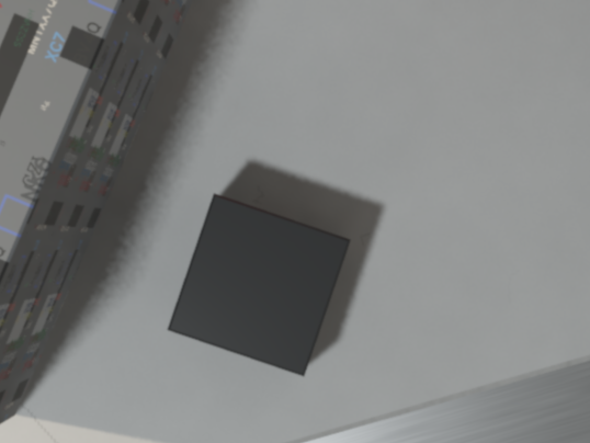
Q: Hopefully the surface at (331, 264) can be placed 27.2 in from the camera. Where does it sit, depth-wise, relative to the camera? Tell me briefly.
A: About 28.5 in.
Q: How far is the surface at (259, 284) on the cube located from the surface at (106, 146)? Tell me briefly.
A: Straight line: 2.7 in.
